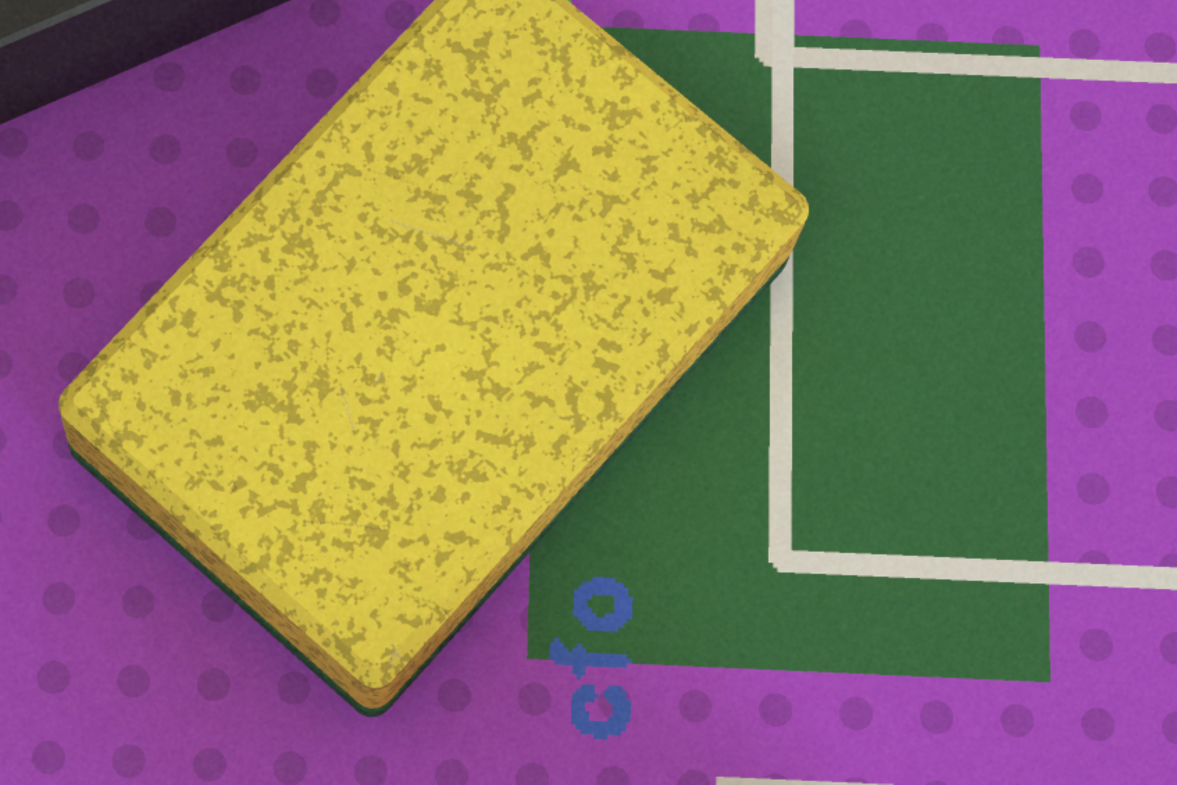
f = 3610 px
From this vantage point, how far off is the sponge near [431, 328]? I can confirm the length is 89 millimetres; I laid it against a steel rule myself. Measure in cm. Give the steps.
True size ≈ 8.9 cm (as stated)
Opposite edges: (203, 575), (654, 72)
Apparent size = √((654 - 203)² + (575 - 72)²) = 676 px
Distance from the camera = focal length · true size / apparent size = 3610 · 8.9 / 676 = 47.5 cm
